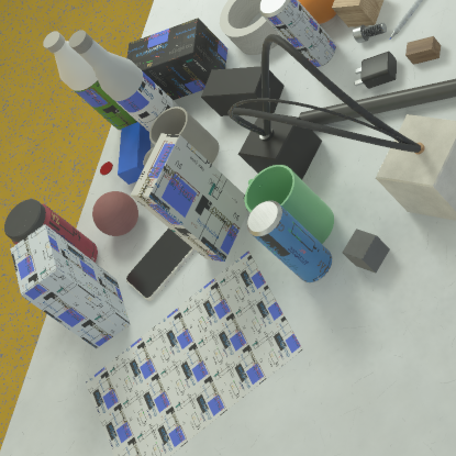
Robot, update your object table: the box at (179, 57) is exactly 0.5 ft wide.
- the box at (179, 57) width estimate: 0.5 ft
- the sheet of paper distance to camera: 9.1 ft
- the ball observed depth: 9.8 ft
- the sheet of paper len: 1.3 ft
